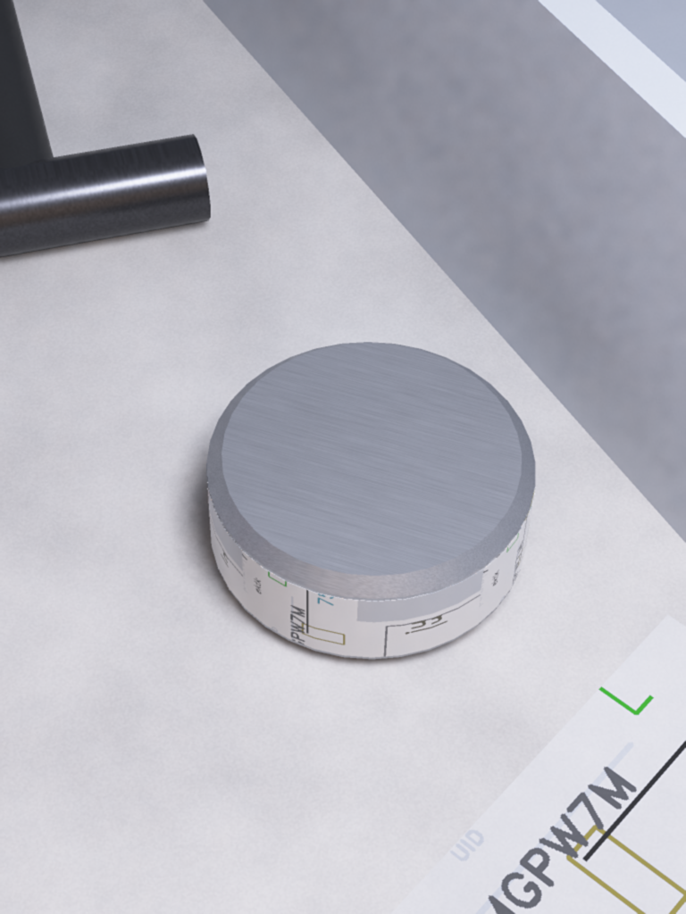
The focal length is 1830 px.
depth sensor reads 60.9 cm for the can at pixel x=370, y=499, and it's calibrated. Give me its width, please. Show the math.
Distance from the camera ≈ 60.9 cm, as given
Edges: (209, 500), (532, 500)
Size in the image = 532 - 209 = 323 px
True size = distance from the camera * size in the image / focal length = 60.9 * 323 / 1830 = 10.7 cm
